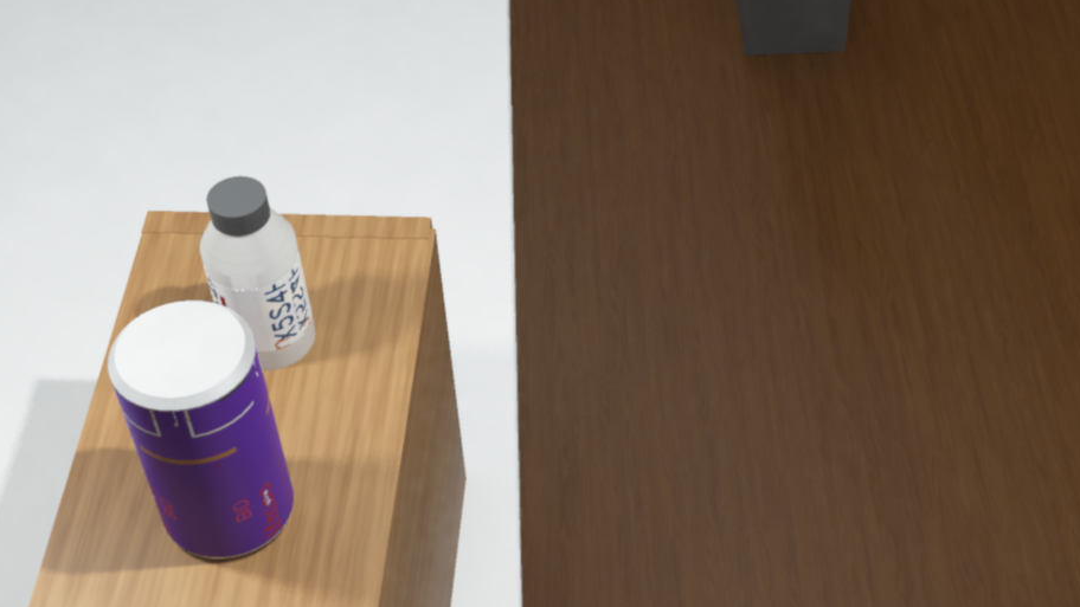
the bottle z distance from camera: 863 mm.
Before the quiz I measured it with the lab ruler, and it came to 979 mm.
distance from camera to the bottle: 979 mm.
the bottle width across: 54 mm.
